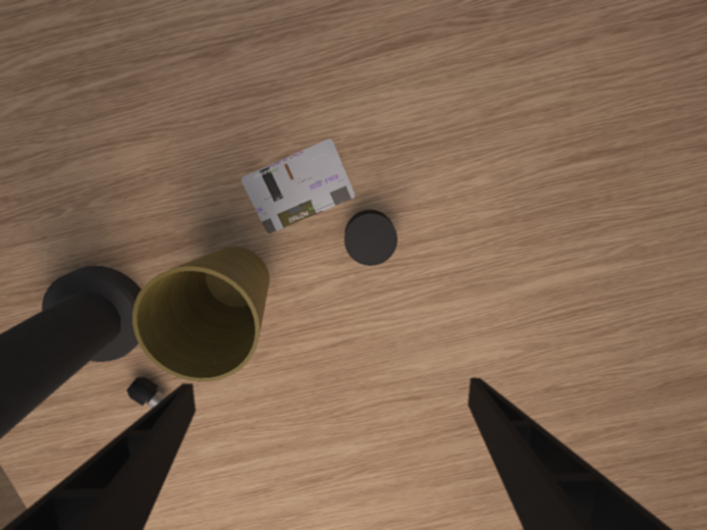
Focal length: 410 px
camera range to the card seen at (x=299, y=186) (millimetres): 356
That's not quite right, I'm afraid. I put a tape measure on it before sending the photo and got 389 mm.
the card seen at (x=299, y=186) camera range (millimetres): 389
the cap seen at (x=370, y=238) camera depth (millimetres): 379
